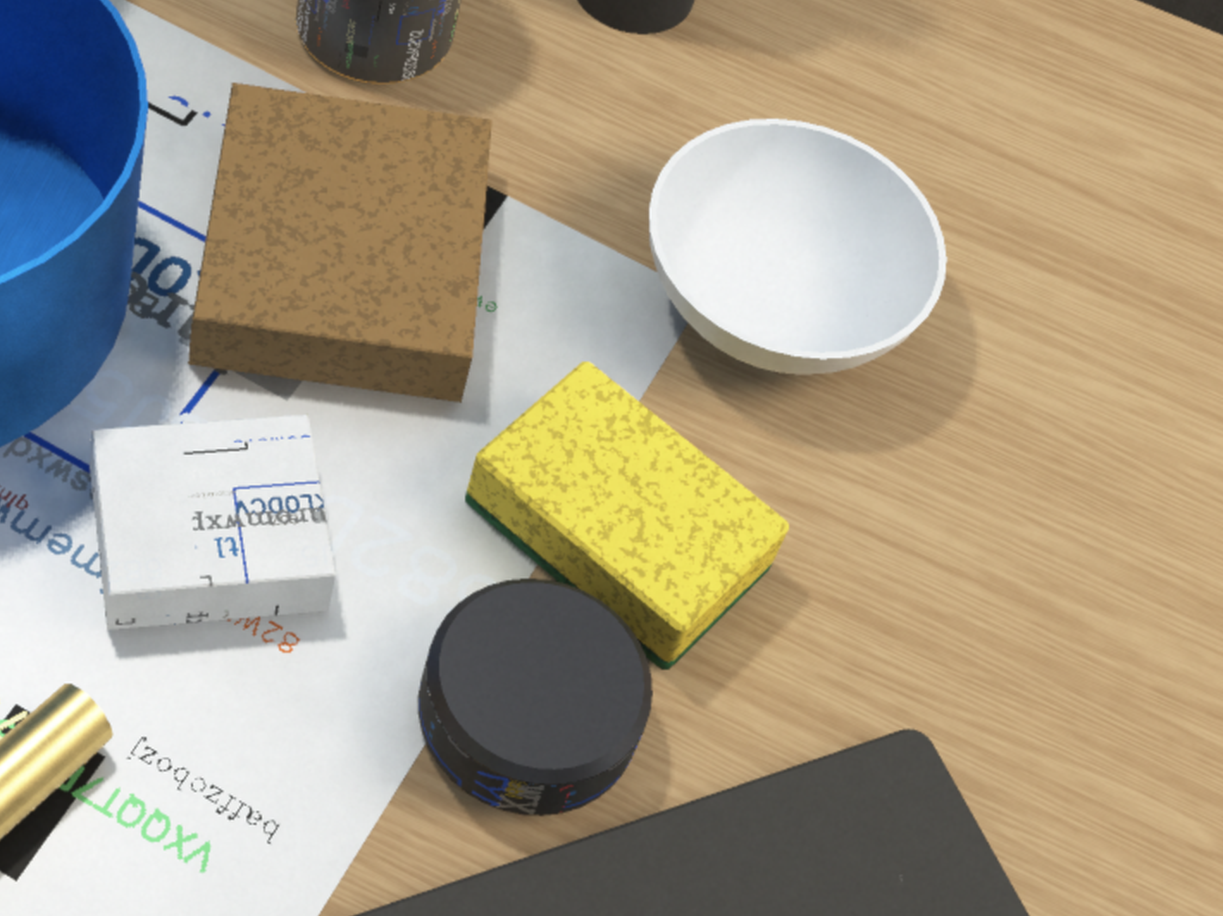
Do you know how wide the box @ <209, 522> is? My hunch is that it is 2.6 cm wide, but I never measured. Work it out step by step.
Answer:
Distance from the camera ≈ 95.0 cm
Edges: (97, 530), (323, 510)
Size in the image = √((323 − 97)² + (530 − 510)²) = 227 px
Focal length ≈ 2480 px
Actual size = distance from the camera × size in the image / focal length = 95.0 × 227 / 2480 = 8.7 cm
